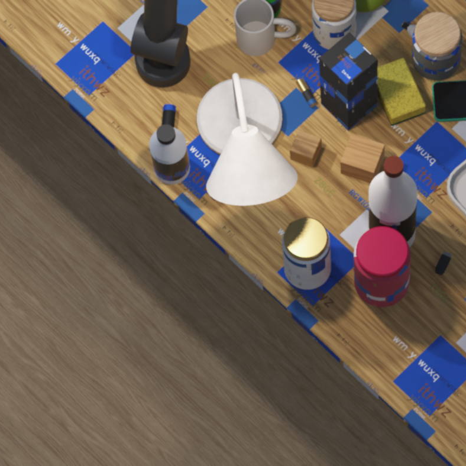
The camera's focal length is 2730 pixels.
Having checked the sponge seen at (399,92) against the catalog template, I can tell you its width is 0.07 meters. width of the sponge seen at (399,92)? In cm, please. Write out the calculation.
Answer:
True size = 7.0 cm (your figure)
So the width is 7.0 cm.
